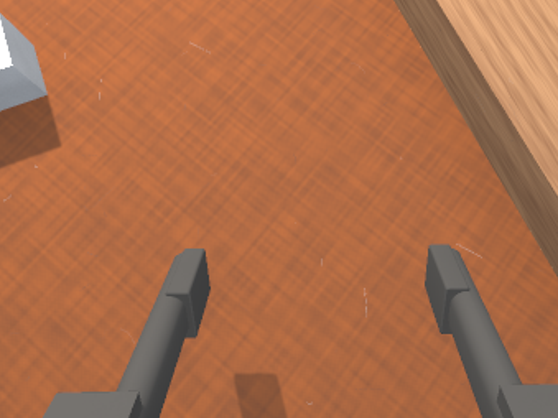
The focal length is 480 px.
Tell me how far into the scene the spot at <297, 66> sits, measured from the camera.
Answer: 25.1 cm
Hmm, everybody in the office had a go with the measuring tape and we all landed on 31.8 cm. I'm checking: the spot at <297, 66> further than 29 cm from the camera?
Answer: Yes
